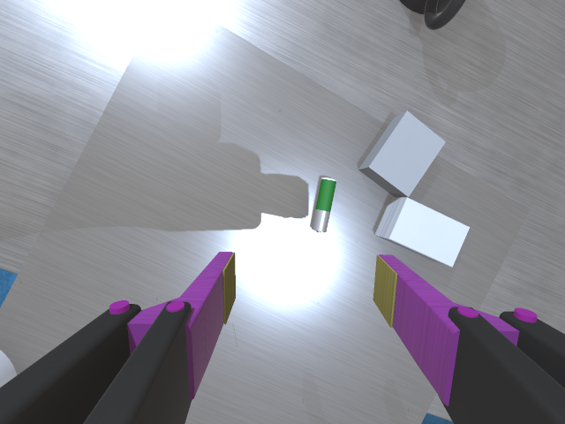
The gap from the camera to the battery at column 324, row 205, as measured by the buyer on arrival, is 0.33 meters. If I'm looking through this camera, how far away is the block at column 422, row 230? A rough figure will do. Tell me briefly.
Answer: 0.32 meters from the camera.
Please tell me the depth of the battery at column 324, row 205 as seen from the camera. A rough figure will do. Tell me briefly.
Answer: Using the given value, 0.33 meters.
